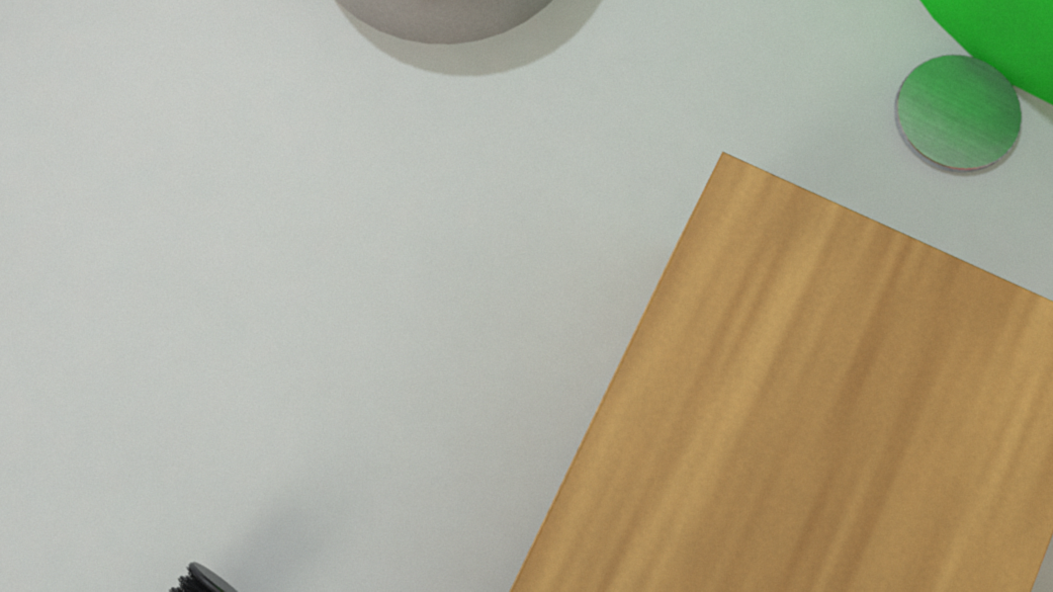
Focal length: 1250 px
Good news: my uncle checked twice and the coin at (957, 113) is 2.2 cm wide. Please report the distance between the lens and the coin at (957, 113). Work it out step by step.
True size = 2.2 cm (your figure)
Endpoints: (913, 69), (1001, 157)
Size in the image = √((1001 - 913)² + (157 - 69)²) = 124 px
Depth = focal length · true size / size in the image = 1250 · 2.2 / 124 = 22.2 cm
